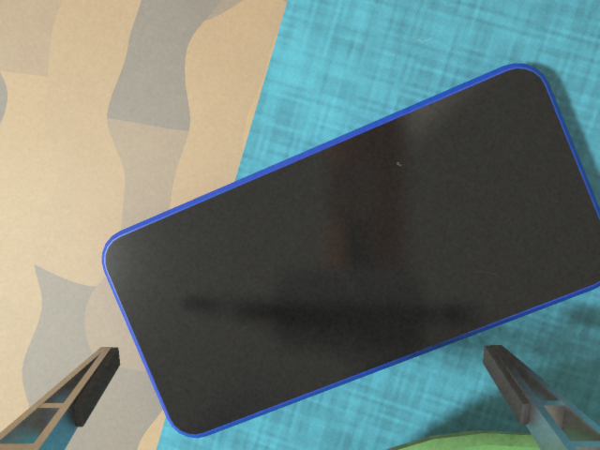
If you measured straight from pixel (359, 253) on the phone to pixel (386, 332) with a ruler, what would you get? In the real scene, pixel (359, 253) on the phone and pixel (386, 332) are separated by 2.6 cm, point to point.
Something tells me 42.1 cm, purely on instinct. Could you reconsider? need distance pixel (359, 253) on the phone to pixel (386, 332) The distance from pixel (359, 253) on the phone to pixel (386, 332) is 2.6 cm.
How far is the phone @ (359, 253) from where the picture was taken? The camera is separated from the phone @ (359, 253) by 17.4 cm.
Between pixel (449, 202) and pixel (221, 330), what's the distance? From pixel (449, 202) to pixel (221, 330) it is 8.3 cm.
